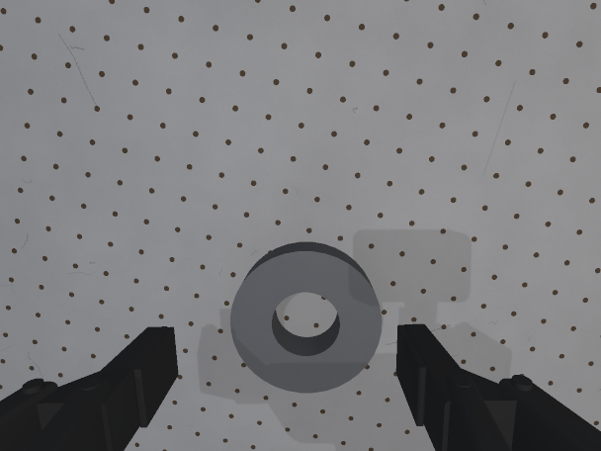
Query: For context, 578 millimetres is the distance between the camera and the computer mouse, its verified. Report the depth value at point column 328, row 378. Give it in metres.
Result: 0.176 metres
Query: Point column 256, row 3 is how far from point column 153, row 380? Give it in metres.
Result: 0.158 metres
